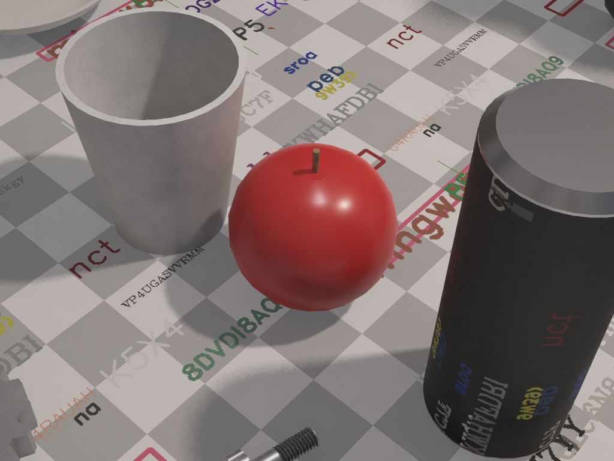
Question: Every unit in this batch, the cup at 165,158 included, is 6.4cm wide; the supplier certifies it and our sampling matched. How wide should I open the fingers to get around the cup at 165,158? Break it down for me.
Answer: True size ≈ 6.4 cm (your figure)
So the width is 6.4 cm.
